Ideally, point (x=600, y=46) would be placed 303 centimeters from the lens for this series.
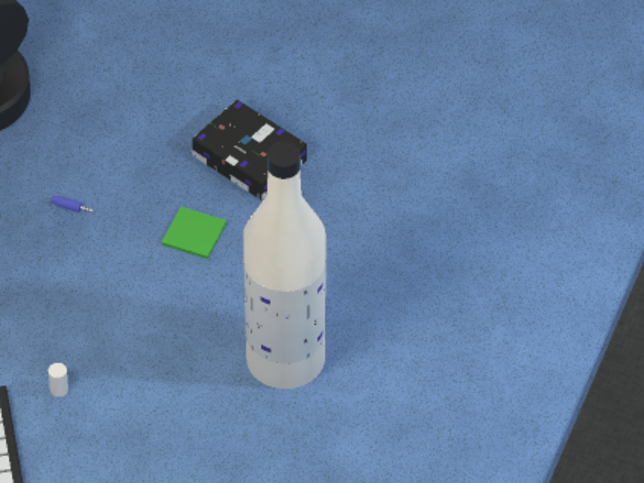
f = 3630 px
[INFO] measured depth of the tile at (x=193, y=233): 360 centimeters.
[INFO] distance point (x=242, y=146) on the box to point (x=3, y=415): 39 centimeters.
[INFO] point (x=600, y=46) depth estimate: 376 centimeters.
